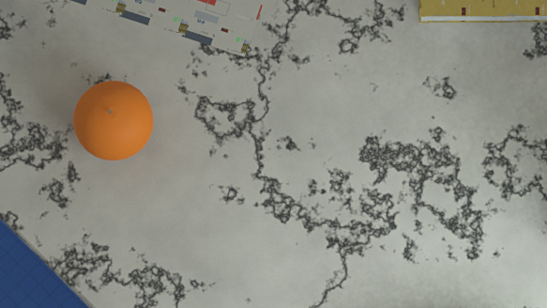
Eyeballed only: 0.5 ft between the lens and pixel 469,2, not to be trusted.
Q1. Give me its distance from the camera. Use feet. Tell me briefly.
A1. I'd say 11.9 ft.

